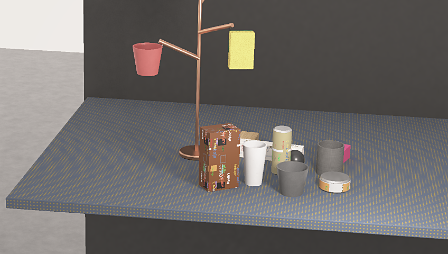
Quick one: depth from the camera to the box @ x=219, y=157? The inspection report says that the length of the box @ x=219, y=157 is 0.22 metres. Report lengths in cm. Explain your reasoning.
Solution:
Real size = 22.0 cm (given)
Opposite edges: (218, 190), (220, 124)
Size in pixels = sqrt((220 - 218)**2 + (190 - 124)**2) = 66 px
Focal length ~ 1090 px
Distance from the camera = focal length * real size / size in pixels = 1090 * 22.0 / 66 = 363.3 cm
